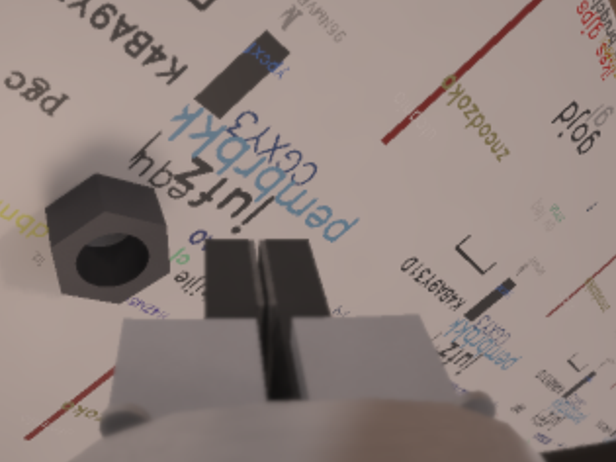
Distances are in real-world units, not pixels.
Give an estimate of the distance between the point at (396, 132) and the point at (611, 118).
roughly 0.105 m

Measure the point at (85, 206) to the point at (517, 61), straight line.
They're about 0.144 m apart.

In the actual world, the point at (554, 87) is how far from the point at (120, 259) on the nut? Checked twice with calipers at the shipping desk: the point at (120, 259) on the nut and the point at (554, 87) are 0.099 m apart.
From what you told me, 0.099 m.

